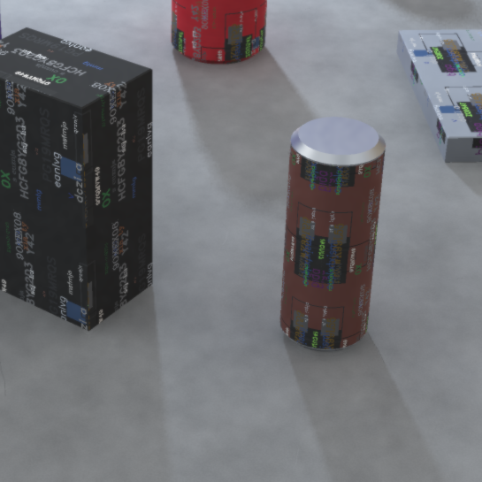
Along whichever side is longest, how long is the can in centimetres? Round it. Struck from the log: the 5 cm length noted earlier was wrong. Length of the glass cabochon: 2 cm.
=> I'd put the can at 14 cm.
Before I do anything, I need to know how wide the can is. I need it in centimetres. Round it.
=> The can: about 5 cm.
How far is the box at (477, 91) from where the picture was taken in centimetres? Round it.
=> Around 107 cm.
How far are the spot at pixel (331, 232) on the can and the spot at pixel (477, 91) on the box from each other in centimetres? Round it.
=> ~35 cm
